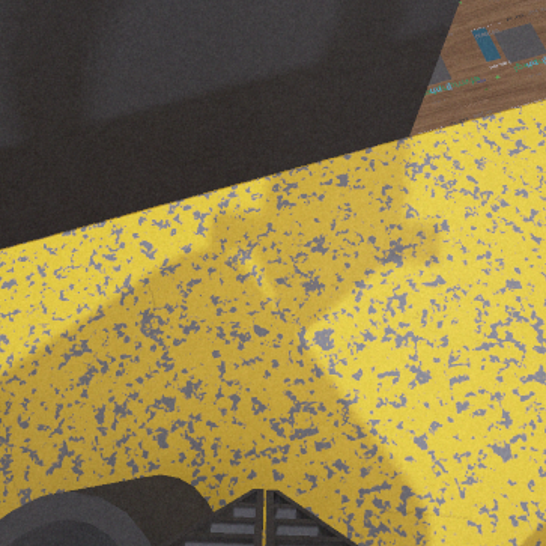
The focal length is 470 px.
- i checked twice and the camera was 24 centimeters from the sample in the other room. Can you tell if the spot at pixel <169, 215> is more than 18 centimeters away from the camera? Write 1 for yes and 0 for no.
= 1
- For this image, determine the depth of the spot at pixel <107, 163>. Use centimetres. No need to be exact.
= 62
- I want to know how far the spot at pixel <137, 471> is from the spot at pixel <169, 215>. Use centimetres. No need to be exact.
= 12
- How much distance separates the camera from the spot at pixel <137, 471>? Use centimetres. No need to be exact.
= 19
